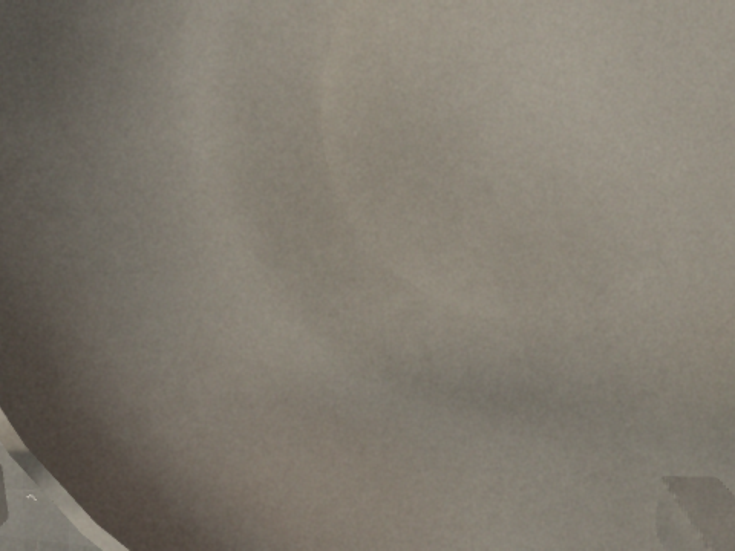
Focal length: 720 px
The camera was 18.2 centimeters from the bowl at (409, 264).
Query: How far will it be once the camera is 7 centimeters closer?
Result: 11.2 centimeters
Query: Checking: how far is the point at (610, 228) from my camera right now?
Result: Around 17.7 centimeters
